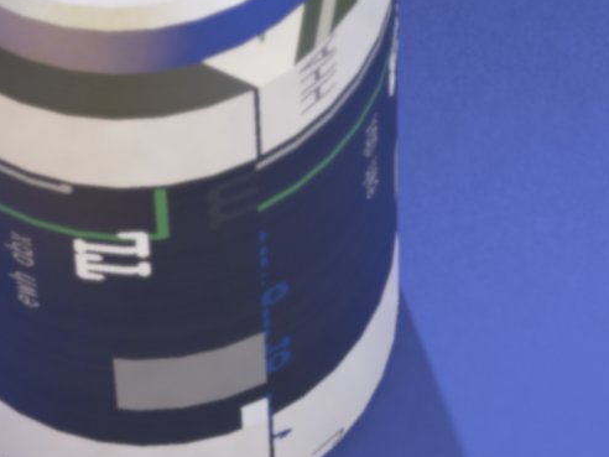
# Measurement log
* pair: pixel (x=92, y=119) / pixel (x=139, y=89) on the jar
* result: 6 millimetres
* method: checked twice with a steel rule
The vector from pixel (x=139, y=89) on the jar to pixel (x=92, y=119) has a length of 6 millimetres.
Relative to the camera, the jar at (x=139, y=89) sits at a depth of 718 millimetres.
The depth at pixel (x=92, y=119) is 719 millimetres.
